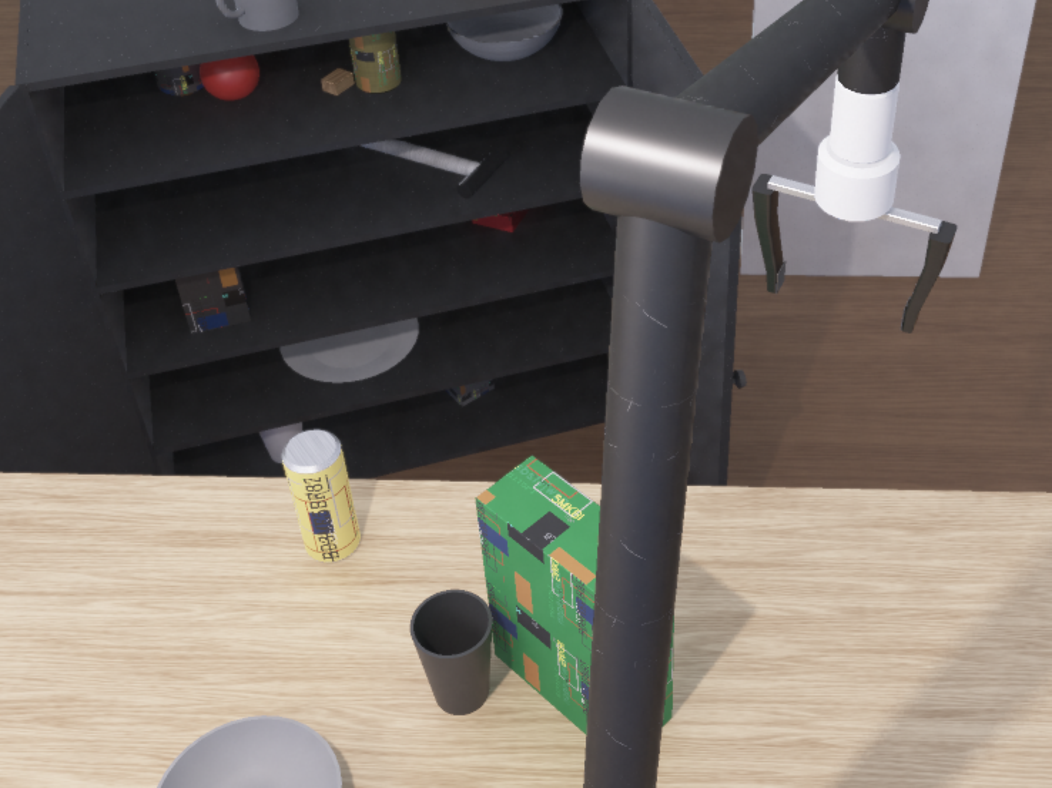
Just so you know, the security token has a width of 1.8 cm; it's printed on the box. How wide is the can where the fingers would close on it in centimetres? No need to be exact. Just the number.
5
